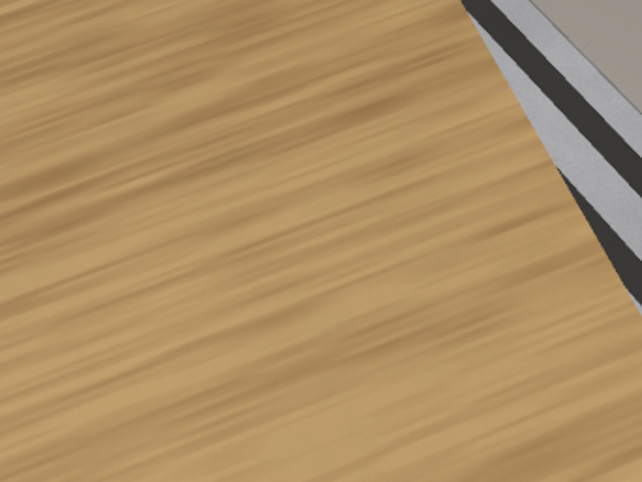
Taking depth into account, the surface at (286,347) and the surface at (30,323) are 69mm apart.
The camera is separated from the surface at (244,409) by 218mm.
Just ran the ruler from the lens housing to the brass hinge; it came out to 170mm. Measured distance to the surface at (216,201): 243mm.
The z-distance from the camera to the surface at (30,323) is 233mm.
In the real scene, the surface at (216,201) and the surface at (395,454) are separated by 85mm, point to point.
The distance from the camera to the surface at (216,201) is 243mm.
